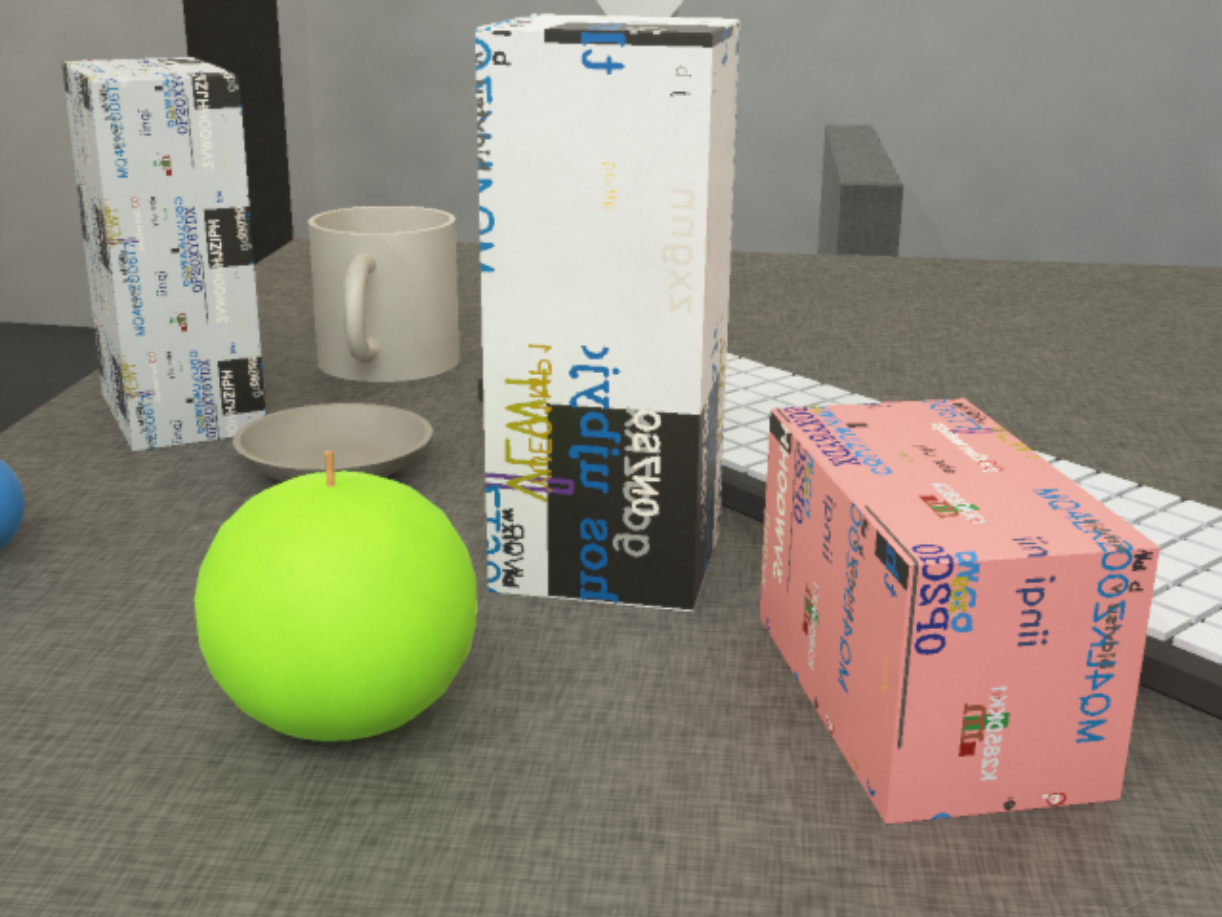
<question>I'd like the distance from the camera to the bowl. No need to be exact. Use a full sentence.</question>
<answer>Measured from the camera, the bowl is 65 cm away.</answer>
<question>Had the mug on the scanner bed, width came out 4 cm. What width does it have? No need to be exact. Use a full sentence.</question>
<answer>Edge to edge, the mug spans 4 cm.</answer>
